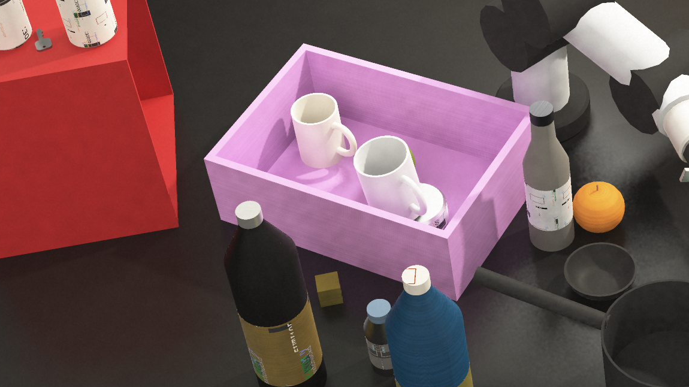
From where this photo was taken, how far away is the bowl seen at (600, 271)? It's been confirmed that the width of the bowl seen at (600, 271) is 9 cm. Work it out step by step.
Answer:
Actual span ~ 9.0 cm (your figure)
Edge pixels: (564, 271), (636, 271)
Span in the image = 636 - 564 = 72 px
Focal length ~ 1670 px
Distance = focal length * actual span / span in the image = 1670 * 9.0 / 72 = 208.8 cm
